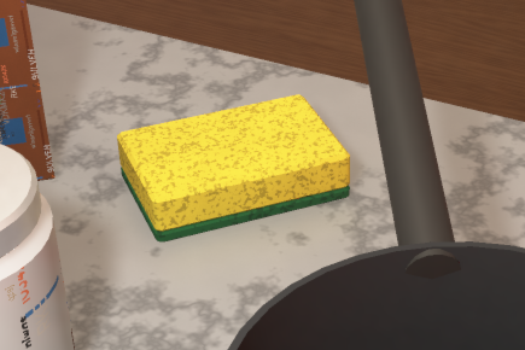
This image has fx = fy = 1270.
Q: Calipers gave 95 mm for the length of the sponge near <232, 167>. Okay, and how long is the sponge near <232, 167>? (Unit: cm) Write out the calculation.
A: True span ≈ 9.5 cm (from the question)
So the length is 9.5 cm.
